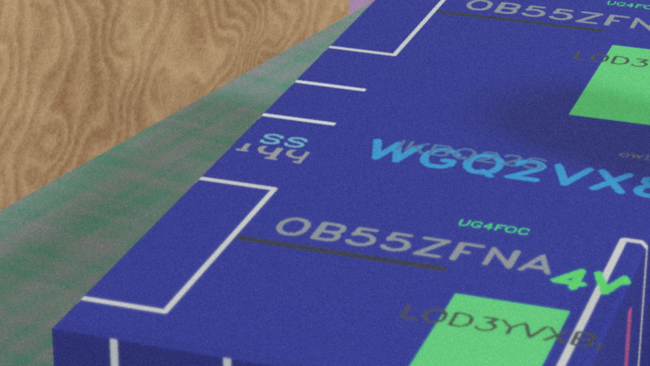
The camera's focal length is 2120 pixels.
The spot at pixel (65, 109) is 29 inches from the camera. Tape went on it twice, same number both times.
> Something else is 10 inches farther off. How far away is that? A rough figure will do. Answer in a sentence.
Going by the figure you gave, it's 39 inches.
